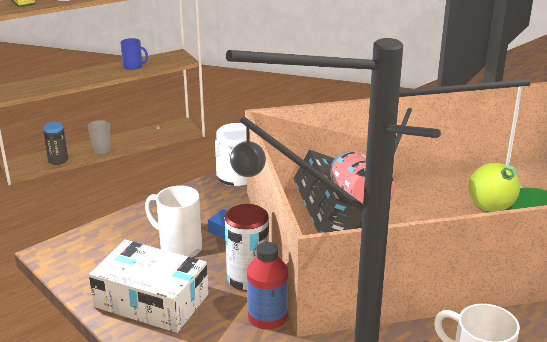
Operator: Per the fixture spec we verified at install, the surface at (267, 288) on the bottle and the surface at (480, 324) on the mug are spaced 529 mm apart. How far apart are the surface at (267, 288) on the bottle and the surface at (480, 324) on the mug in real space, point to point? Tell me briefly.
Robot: No need to estimate: it's 529 mm.
